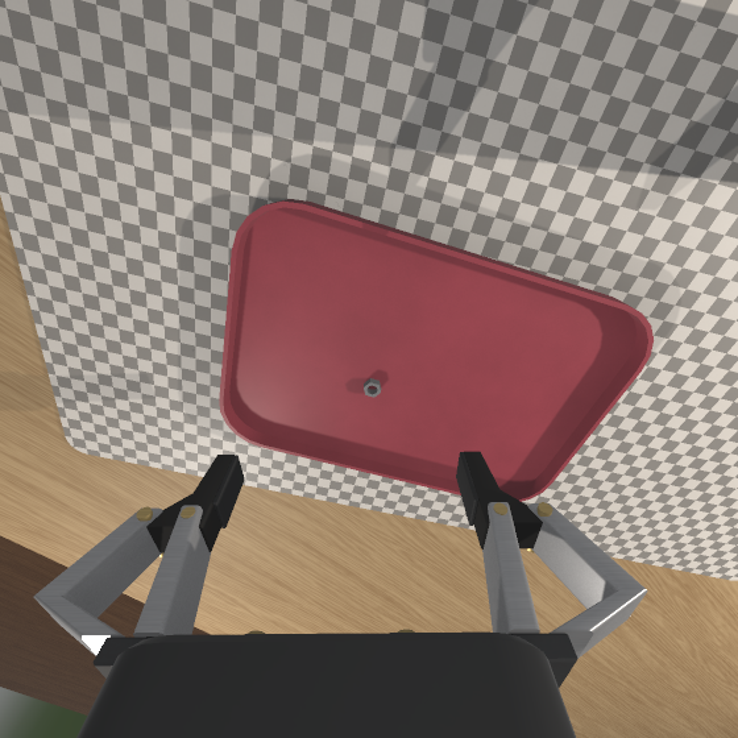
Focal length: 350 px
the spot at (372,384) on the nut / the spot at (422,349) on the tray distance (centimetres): 3.6
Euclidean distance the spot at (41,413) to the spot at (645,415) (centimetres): 40.2
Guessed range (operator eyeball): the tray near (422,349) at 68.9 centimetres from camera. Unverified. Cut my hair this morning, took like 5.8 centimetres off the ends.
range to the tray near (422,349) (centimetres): 20.3
